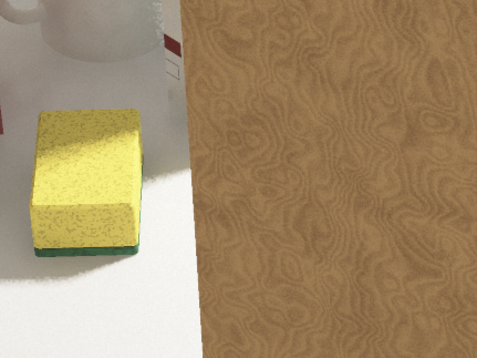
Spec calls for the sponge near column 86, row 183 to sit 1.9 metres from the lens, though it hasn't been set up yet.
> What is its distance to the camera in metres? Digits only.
1.52
